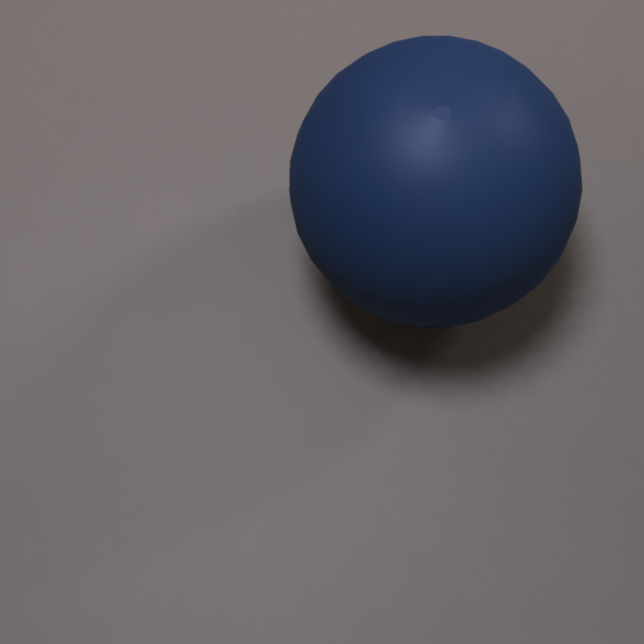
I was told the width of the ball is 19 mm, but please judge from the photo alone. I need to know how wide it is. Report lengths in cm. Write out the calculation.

Depth ≈ 27.6 cm
Opposite edges: (289, 181), (581, 181)
Size in pixels = 581 − 289 = 292 px
Focal length ≈ 1260 px
True size = depth × size in pixels ÷ focal length = 27.6 × 292 ÷ 1260 = 6.4 cm
